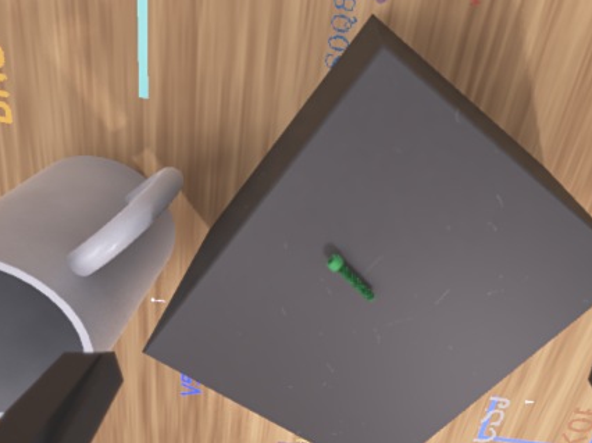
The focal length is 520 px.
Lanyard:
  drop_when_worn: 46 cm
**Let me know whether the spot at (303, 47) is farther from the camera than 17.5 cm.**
Yes

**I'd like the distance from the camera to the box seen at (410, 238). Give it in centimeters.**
15.6

